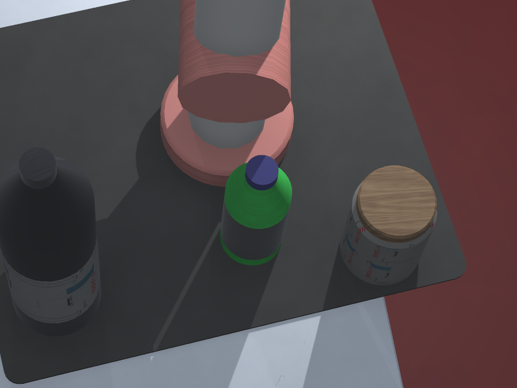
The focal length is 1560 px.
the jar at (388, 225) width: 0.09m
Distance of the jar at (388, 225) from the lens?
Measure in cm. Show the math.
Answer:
True size ≈ 9.0 cm (your figure)
Edges: (348, 212), (428, 238)
Size in pixels = √((428 − 348)² + (238 − 212)²) = 84 px
Distance from the camera = focal length × true size ÷ size in pixels = 1560 × 9.0 ÷ 84 = 167.1 cm
